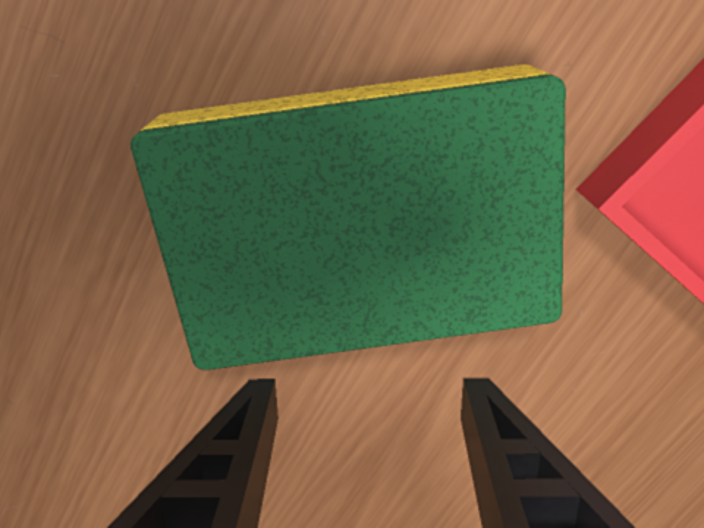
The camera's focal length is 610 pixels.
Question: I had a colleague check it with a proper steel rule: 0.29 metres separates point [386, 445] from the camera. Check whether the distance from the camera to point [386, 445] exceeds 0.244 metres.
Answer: Yes.

